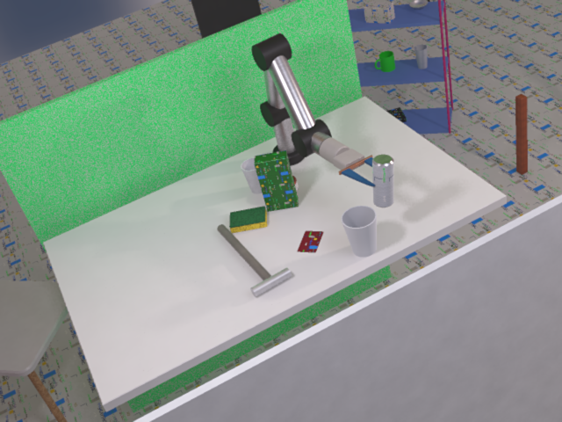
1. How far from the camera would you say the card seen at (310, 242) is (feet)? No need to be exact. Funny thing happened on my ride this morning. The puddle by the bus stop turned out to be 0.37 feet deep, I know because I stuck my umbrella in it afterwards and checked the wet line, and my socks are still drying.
~7 feet.
